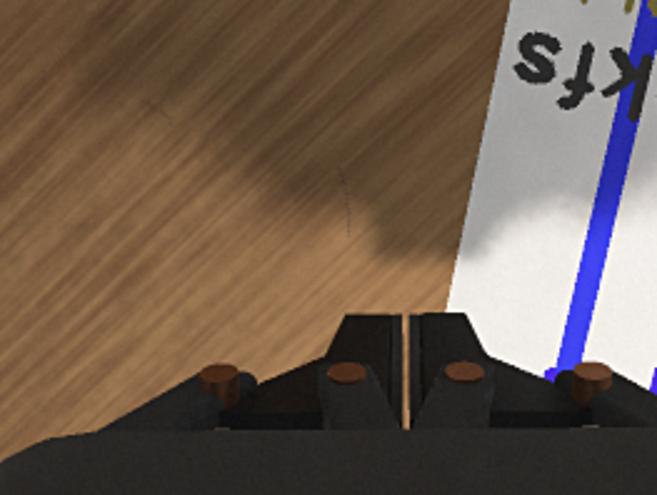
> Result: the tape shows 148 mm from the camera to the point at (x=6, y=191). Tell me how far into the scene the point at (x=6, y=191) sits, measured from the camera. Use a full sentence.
The depth of the point at (x=6, y=191) is 148 mm.
